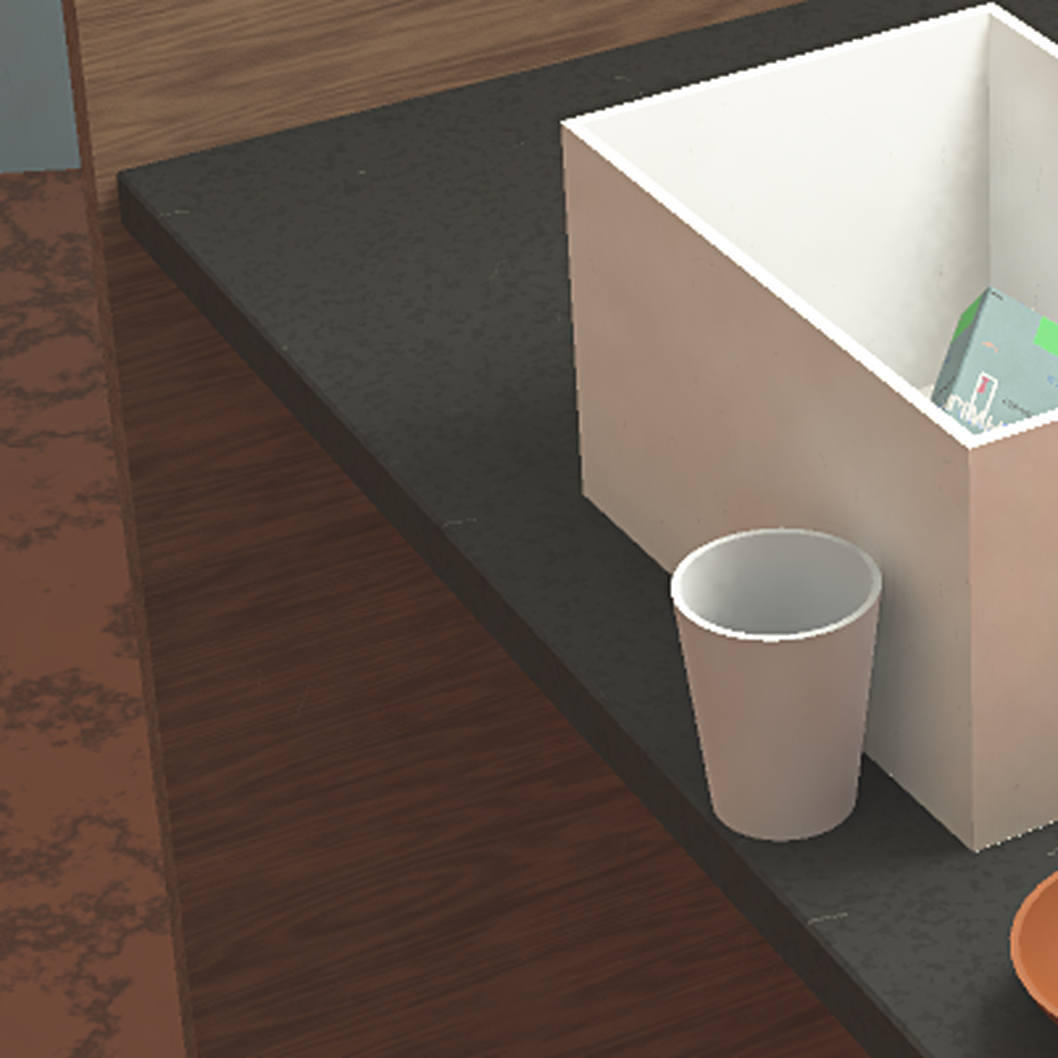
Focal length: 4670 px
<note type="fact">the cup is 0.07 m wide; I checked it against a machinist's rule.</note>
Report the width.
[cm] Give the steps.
Real size = 7.0 cm (your figure)
No estimate is needed, so the answer is 7.0 cm.
